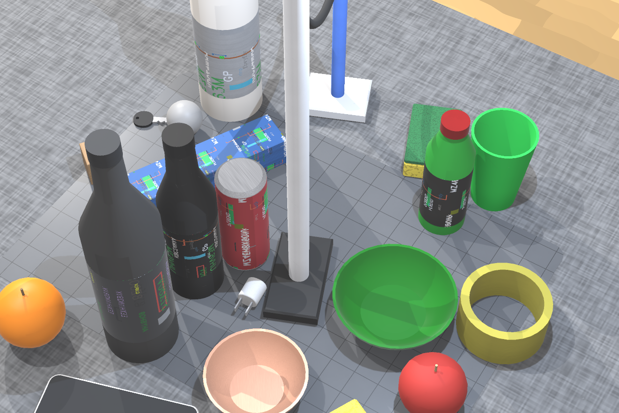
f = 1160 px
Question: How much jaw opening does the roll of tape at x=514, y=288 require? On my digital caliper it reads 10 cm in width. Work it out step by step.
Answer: Physical span = 10.0 cm, as given
No estimate is needed, so the answer is 10.0 cm.
